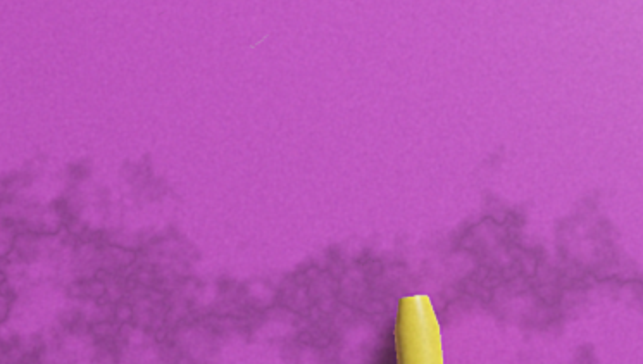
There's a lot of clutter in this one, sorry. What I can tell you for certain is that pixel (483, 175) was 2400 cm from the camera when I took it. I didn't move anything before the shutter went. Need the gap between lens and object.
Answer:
Roughly 19.6 cm. The 2400 cm figure must have the wrong number or unit.
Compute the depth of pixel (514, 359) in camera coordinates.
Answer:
18.6 cm
